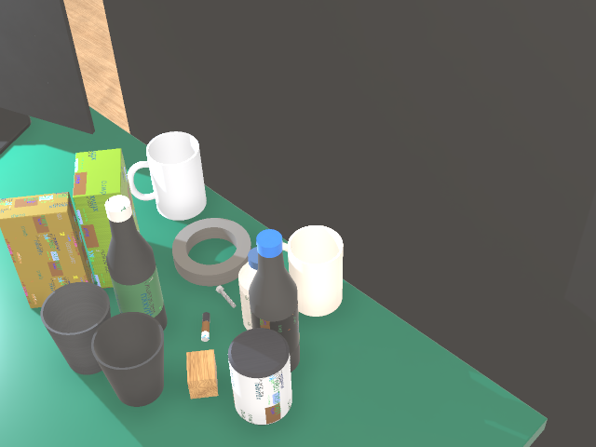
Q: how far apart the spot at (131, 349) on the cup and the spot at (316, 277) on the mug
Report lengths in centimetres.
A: roughly 25.9 cm
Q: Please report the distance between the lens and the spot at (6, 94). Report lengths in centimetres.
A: About 140.4 cm.
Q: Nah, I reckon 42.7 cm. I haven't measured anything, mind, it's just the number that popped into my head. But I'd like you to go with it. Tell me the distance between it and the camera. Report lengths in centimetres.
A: Roughly 140.4 cm.
